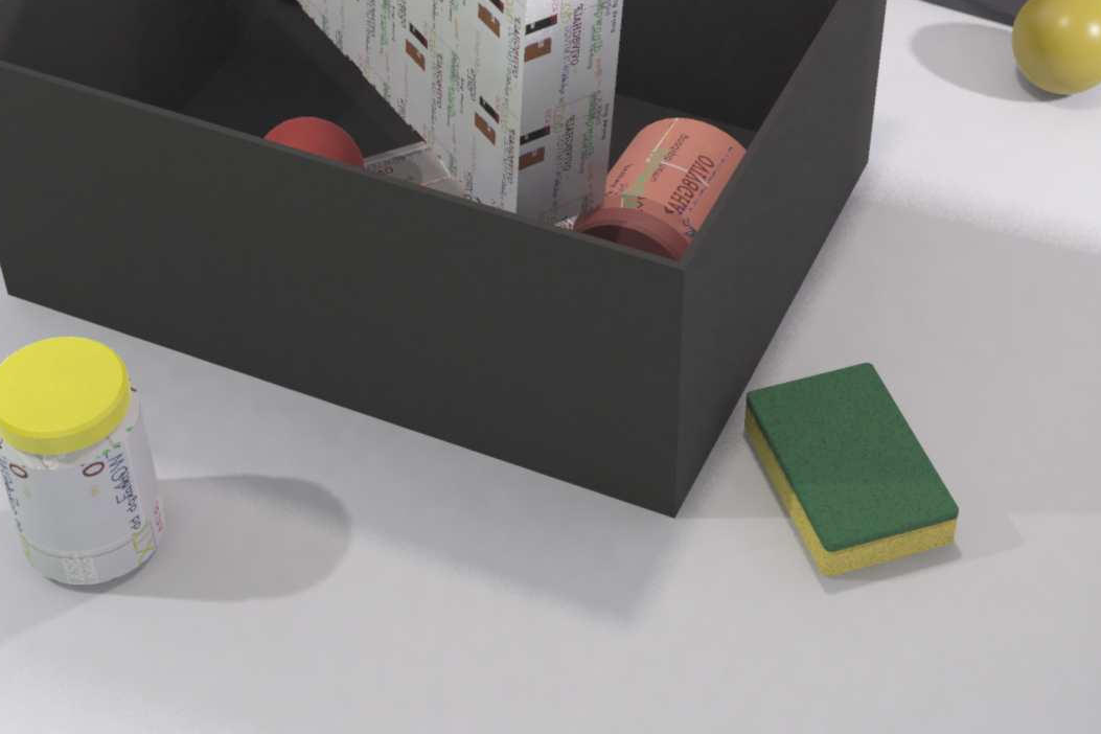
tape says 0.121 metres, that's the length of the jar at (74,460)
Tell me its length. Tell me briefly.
0.121 metres end to end.
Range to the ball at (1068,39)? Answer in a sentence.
That's 1.253 metres.
